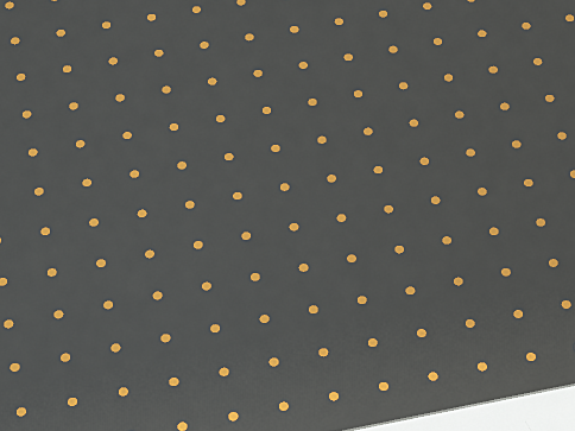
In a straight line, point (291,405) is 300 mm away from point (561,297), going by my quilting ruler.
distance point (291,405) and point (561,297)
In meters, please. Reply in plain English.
It comes to 0.3 m.
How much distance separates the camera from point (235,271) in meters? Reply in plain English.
The camera is 2.03 m from point (235,271).
